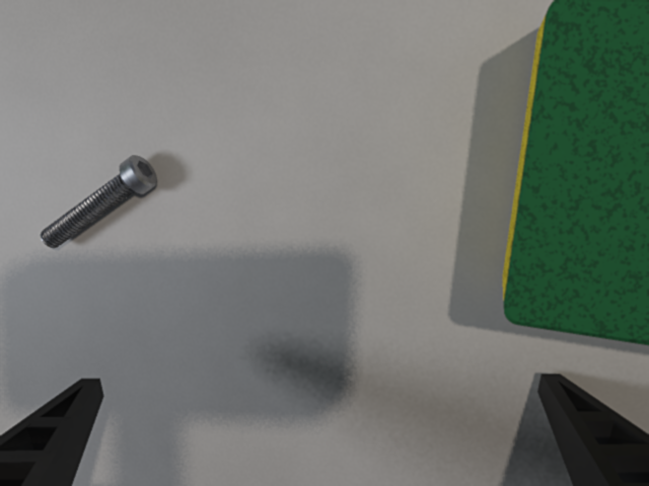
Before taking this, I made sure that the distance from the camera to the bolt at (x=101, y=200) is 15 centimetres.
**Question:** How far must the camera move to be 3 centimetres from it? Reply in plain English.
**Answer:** It works out to 12 centimetres.

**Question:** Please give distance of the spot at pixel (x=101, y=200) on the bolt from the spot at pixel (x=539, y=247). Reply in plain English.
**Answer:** Straight line: 10.1 centimetres.

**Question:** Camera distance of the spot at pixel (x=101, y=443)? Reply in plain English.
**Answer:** It's 17.2 centimetres away.

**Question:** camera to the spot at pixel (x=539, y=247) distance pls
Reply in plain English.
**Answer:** 10.6 centimetres.

